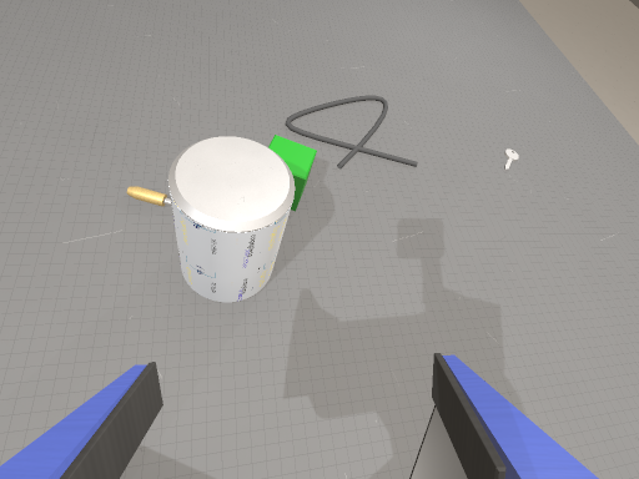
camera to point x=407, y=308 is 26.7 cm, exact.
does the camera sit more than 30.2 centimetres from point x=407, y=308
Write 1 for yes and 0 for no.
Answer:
0
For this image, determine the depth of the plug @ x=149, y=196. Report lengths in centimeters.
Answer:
25.5
